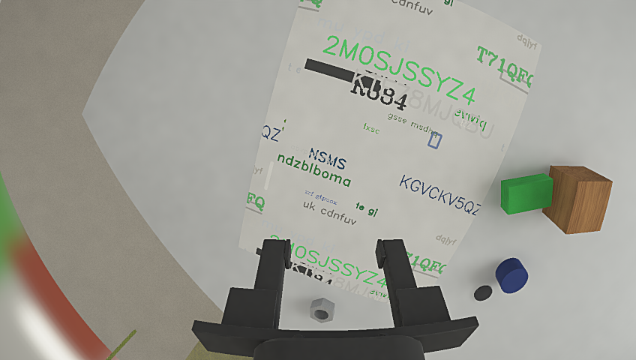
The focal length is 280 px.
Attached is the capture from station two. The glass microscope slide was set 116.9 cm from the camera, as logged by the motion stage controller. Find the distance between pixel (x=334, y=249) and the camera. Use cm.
Roughly 26.5 cm from the viewpoint.
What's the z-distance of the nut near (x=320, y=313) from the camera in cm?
Close to 29.1 cm.
